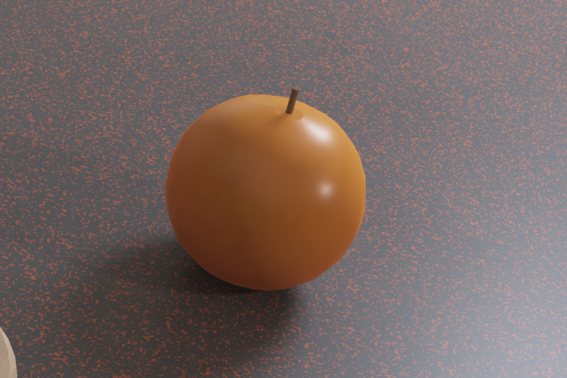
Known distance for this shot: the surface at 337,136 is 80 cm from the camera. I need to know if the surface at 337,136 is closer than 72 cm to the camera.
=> nope
